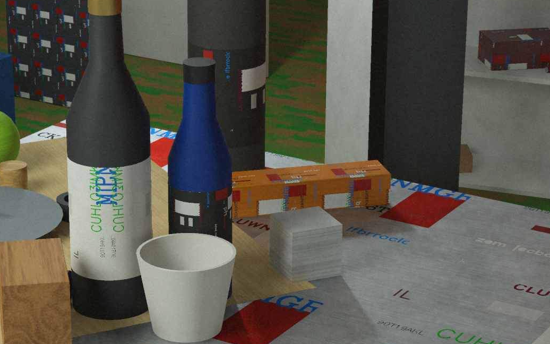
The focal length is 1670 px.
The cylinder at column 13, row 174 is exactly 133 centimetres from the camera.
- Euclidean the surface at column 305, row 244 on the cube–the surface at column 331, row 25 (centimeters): 146
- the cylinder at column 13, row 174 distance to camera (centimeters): 133
